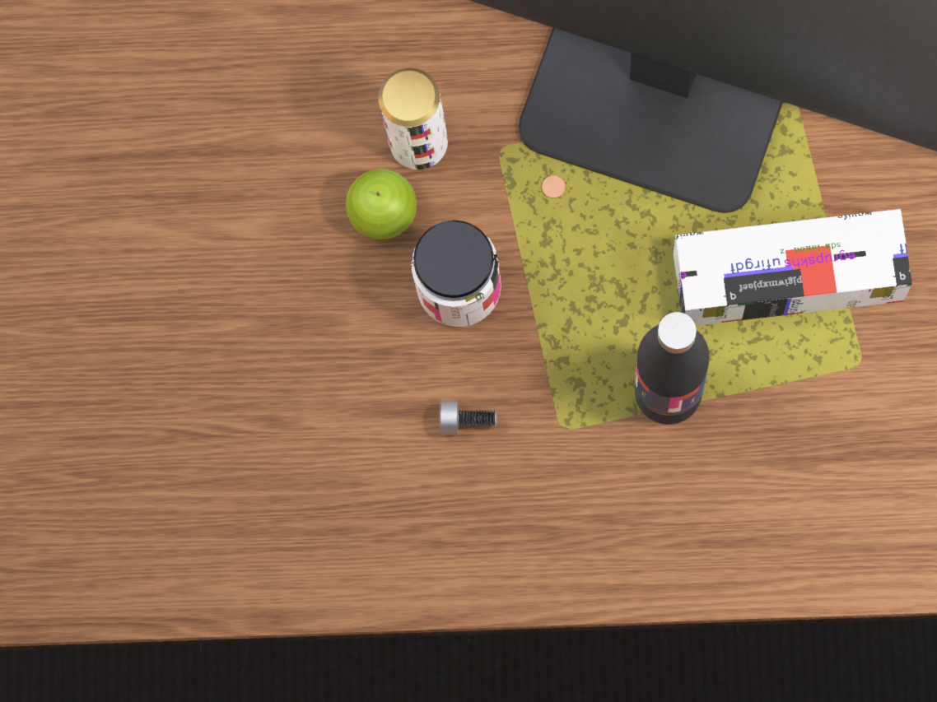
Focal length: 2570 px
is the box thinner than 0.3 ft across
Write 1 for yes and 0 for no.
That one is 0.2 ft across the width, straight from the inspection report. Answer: 1
